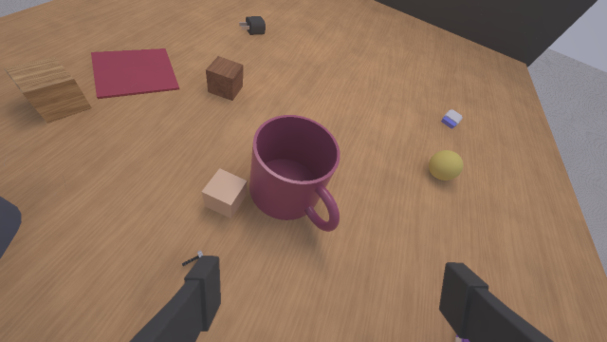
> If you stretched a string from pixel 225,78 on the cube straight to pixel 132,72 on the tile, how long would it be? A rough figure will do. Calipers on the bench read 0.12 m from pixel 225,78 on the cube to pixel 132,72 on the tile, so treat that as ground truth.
I'll go with the given 0.12 m.
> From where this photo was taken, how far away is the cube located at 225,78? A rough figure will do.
0.3 m.
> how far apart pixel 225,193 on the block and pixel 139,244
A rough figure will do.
I get 0.08 m.
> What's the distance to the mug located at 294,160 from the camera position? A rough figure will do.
The depth is 0.29 m.
